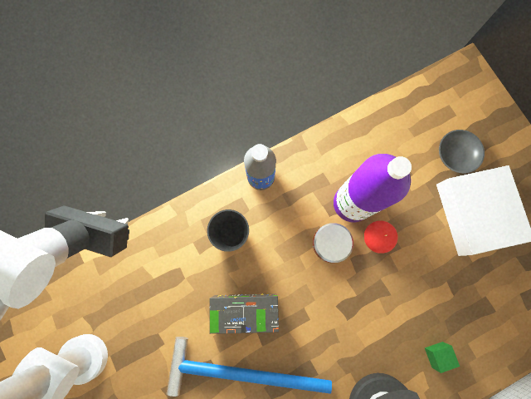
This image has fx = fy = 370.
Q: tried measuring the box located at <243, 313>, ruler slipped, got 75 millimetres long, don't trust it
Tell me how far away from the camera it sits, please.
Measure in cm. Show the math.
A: True size ≈ 13.3 cm
Opposite edges: (209, 314), (277, 312)
Apparent size = √((277 - 209)² + (314 - 312)²) = 68 px
Depth = focal length · true size / apparent size = 370 · 13.3 / 68 = 72.4 cm
